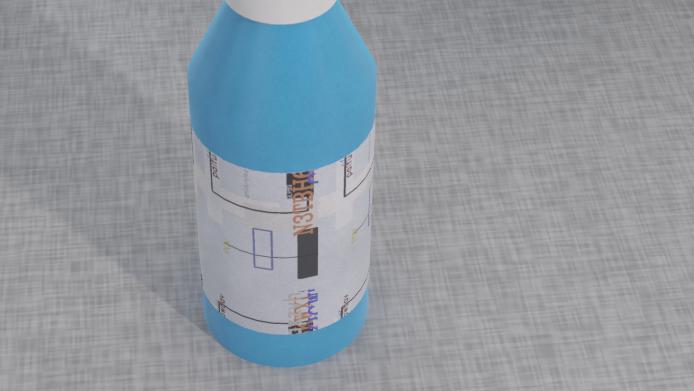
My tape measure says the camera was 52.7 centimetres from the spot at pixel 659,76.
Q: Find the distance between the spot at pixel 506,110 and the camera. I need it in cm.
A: 51.2
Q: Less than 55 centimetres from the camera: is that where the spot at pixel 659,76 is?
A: Yep
